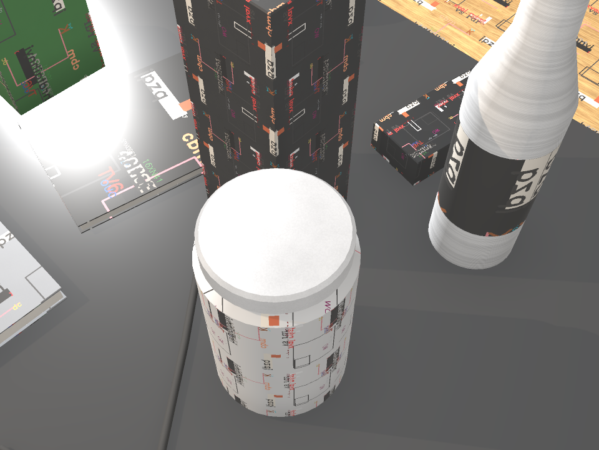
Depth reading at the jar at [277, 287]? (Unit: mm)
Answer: 304
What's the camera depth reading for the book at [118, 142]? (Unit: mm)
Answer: 528
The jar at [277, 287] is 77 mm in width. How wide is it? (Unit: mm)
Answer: 77
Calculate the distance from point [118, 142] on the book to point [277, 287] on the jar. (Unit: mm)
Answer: 273
